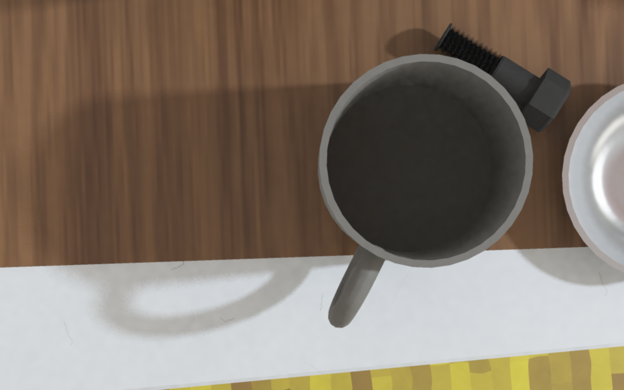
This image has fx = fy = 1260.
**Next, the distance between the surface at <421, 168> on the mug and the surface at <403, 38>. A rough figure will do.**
0.06 metres.

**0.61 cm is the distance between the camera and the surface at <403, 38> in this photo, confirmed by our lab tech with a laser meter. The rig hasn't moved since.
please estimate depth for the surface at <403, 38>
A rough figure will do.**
Roughly 0.61 metres. The 0.61 cm figure must have the wrong number or unit.

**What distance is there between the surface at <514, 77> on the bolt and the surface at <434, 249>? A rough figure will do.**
0.09 metres.

